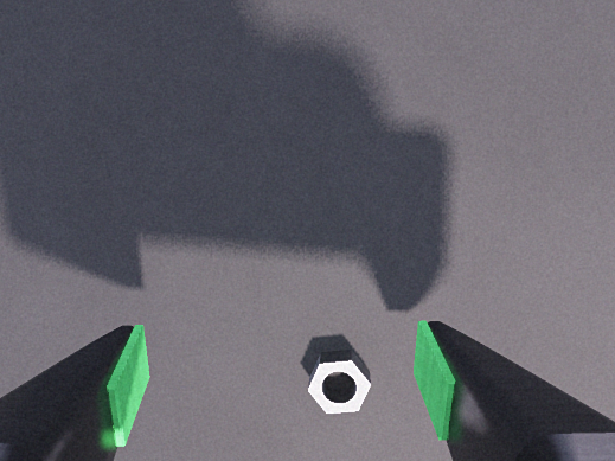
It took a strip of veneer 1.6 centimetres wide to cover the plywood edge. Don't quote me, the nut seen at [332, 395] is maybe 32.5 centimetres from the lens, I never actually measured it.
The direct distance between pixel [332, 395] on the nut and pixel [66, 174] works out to 10.2 centimetres.
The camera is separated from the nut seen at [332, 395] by 16.6 centimetres.
